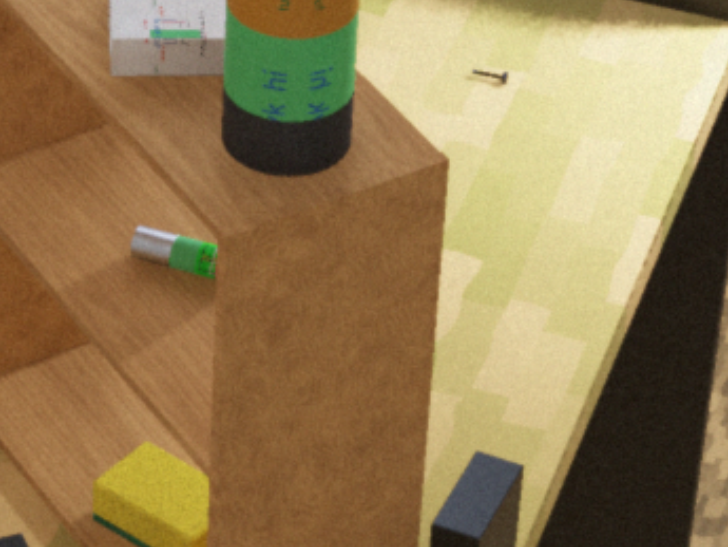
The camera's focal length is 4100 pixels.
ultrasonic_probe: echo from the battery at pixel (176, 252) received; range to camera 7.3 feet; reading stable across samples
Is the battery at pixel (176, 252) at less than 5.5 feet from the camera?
No

